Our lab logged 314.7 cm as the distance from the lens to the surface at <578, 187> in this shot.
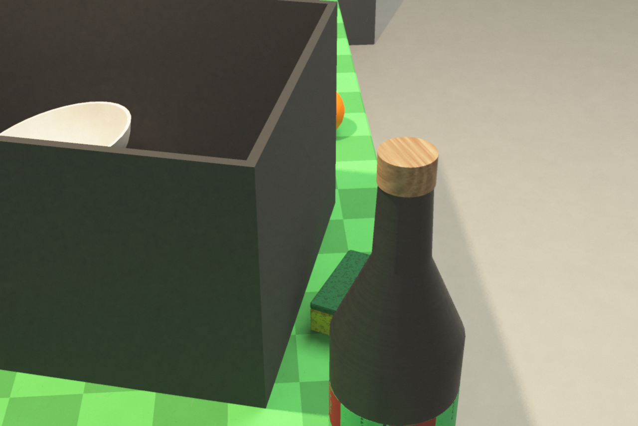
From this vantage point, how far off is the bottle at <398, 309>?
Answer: 66.1 cm.
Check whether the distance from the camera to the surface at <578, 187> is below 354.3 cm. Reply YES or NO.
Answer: YES
